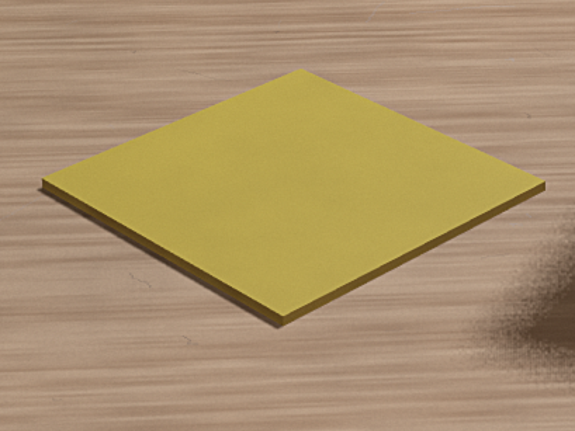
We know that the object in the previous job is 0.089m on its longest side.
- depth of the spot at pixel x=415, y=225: 0.578m
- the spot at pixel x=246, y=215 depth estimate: 0.584m
